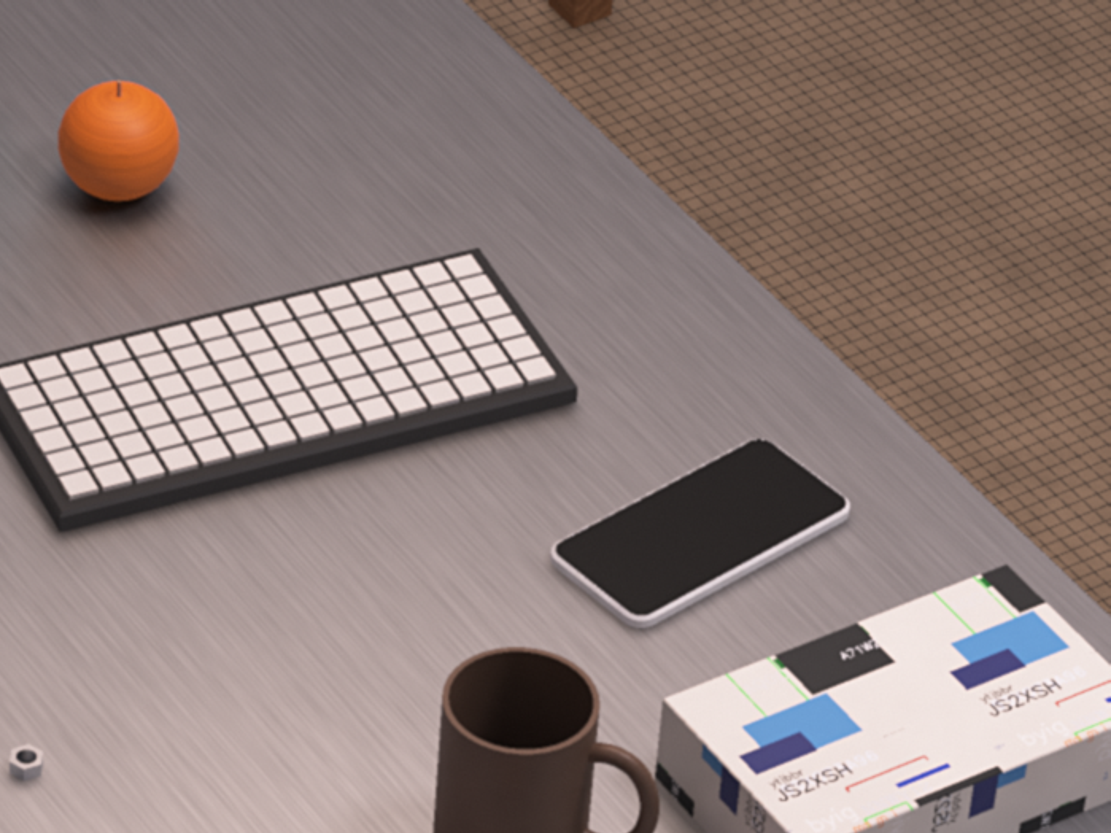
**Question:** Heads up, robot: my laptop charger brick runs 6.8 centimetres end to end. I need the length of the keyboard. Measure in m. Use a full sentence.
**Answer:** The true length of the keyboard, not its pixel size, is 0.3 m.

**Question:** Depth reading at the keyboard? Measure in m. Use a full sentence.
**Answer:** In camera coordinates, the keyboard has a depth of 3.18 m.

